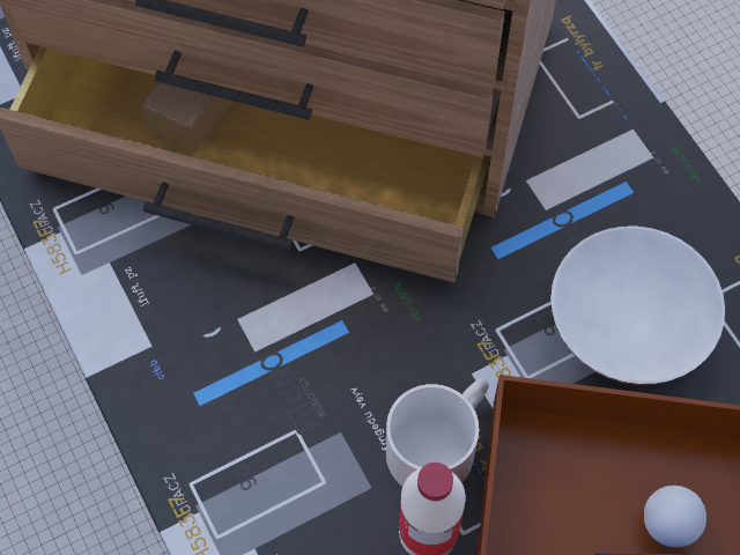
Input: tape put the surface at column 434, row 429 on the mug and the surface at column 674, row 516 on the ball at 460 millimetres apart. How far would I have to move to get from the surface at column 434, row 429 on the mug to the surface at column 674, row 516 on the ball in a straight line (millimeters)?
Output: 460
